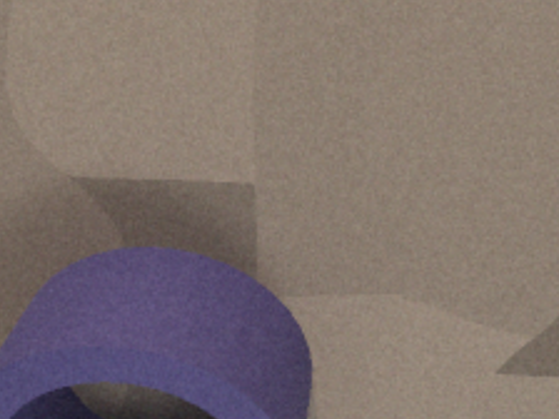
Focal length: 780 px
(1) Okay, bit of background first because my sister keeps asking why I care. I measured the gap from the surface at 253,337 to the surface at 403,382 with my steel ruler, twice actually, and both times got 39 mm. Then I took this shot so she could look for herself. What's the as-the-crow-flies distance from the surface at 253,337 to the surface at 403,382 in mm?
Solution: 39 mm
